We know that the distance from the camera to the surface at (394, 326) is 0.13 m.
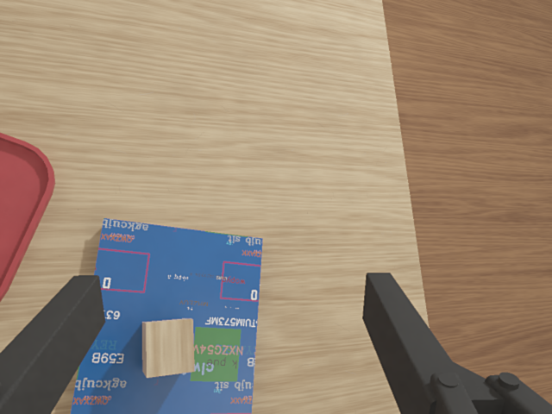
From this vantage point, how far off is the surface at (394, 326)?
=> 0.13 m
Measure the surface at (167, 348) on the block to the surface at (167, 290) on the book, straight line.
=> 0.07 m
